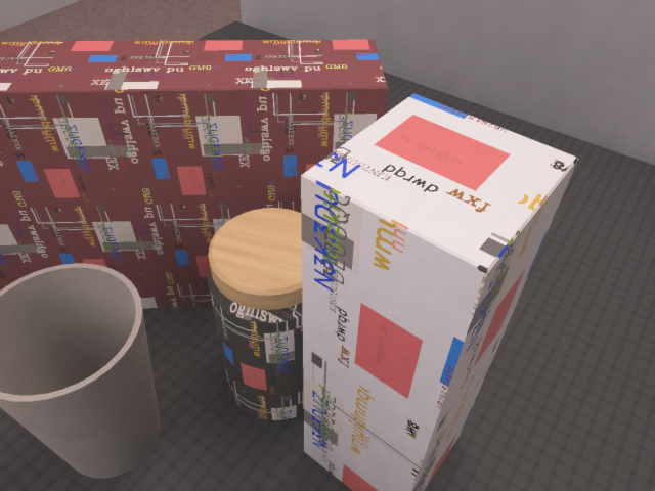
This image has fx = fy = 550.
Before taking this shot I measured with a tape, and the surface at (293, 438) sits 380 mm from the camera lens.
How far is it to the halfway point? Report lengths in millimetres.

190 mm.

